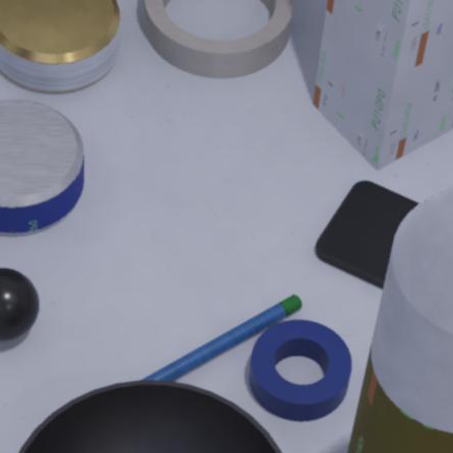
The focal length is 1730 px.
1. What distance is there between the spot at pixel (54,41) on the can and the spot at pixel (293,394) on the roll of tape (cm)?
Straight line: 29.2 cm.
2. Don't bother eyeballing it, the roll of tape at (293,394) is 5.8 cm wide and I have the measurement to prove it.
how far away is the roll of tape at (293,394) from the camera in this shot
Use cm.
Depth: 99 cm.
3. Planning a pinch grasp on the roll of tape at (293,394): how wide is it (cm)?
5.8 cm wide.
